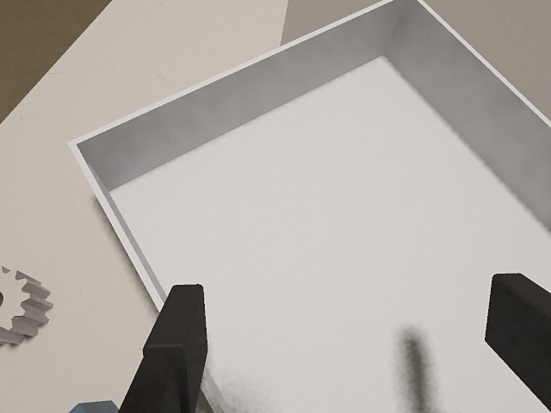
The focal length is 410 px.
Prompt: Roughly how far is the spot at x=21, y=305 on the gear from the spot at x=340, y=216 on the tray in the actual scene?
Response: 14.7 centimeters.

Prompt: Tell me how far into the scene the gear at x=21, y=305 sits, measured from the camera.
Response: 16.5 centimeters.

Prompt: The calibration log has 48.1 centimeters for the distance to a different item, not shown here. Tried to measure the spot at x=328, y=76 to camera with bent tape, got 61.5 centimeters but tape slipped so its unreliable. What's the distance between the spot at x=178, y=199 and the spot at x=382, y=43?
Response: 15.1 centimeters.

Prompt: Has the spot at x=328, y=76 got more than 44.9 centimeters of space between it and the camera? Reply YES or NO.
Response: NO.

